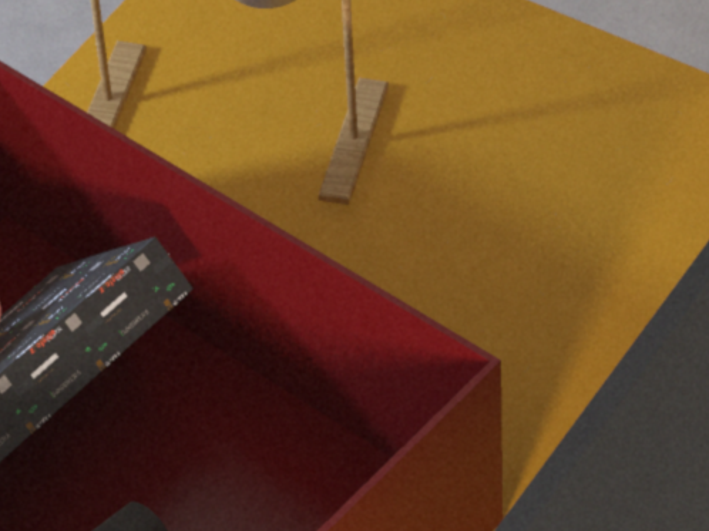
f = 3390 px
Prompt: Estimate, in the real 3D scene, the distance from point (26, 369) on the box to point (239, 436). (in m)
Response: roughly 0.24 m

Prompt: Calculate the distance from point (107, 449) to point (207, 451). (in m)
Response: roughly 0.09 m

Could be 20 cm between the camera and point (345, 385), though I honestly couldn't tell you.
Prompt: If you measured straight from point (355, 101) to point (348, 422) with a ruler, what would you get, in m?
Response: My estimate is 0.36 m.

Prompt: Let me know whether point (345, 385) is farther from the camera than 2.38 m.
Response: Yes.

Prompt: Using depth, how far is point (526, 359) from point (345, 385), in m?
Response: That's roughly 0.19 m.

